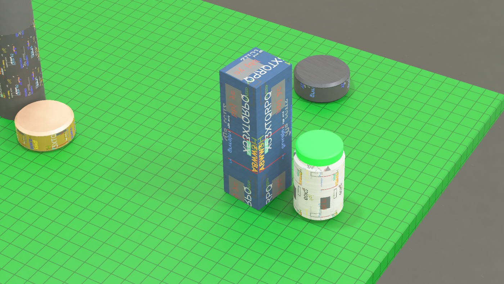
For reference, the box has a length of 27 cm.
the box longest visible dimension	27 cm
